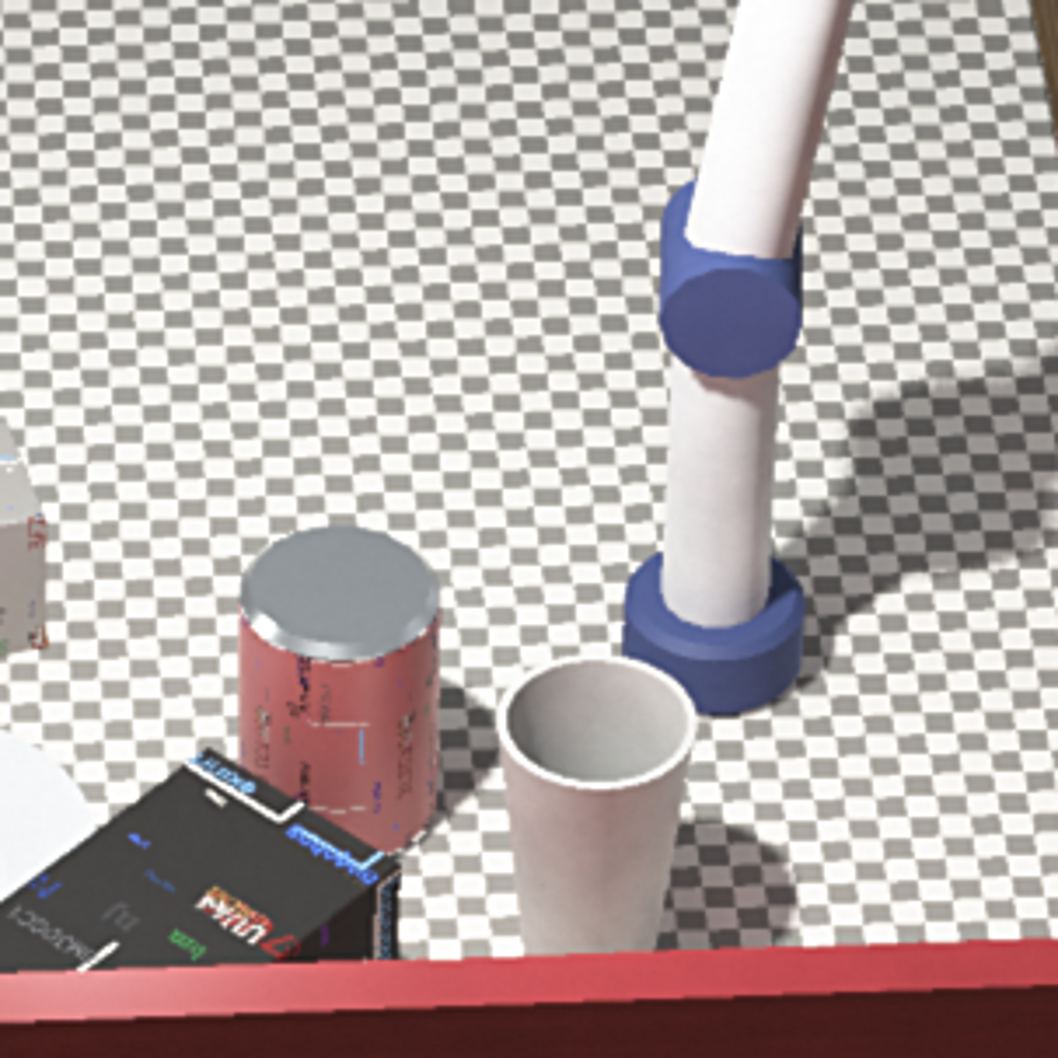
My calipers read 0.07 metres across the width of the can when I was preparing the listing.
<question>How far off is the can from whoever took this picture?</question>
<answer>3.2 metres</answer>
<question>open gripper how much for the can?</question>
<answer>0.07 metres</answer>
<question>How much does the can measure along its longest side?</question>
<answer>0.11 metres</answer>
